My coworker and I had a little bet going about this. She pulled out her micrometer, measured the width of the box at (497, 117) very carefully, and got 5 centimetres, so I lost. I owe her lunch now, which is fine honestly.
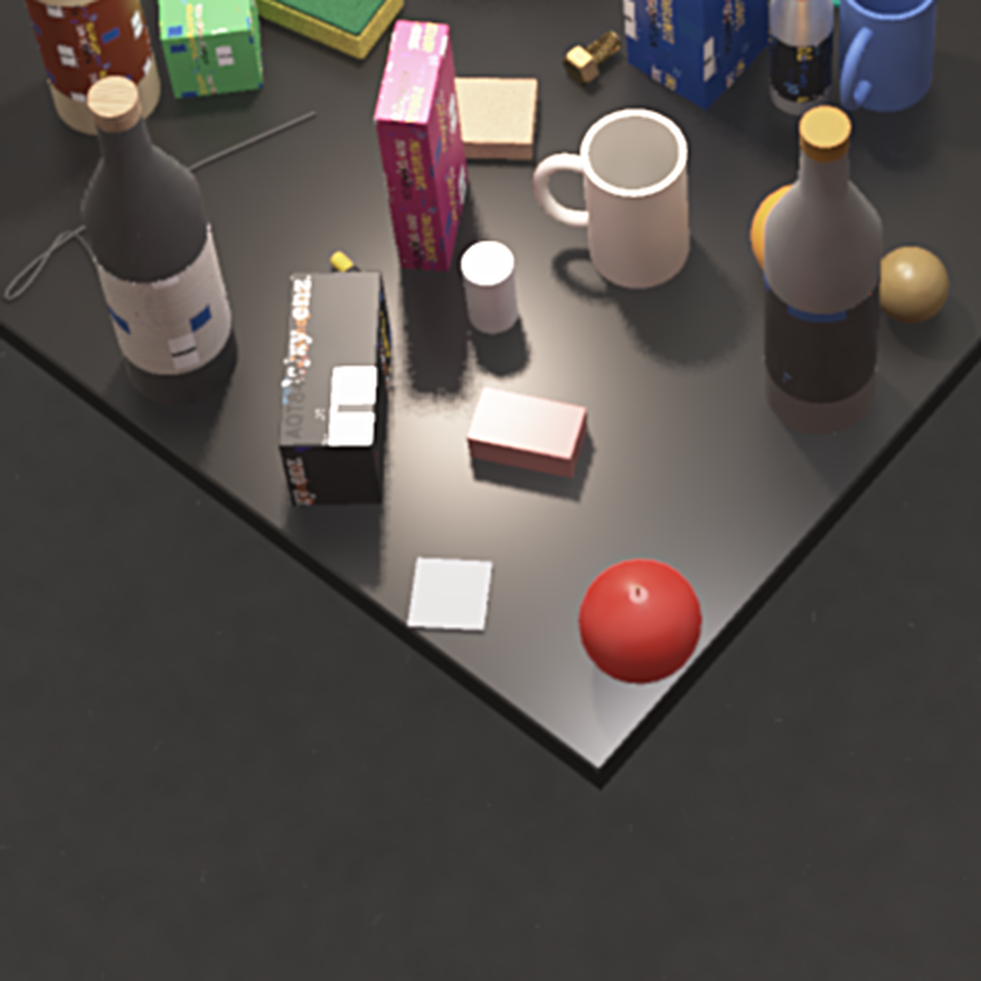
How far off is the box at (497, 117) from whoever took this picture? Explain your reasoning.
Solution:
True span = 5.0 cm (given)
Edge pixels: (462, 119), (535, 119)
Apparent span = 535 − 462 = 73 px
Focal length ≈ 3290 px
Distance from the camera = focal length × true span / apparent span = 3290 × 5.0 / 73 = 225.3 cm
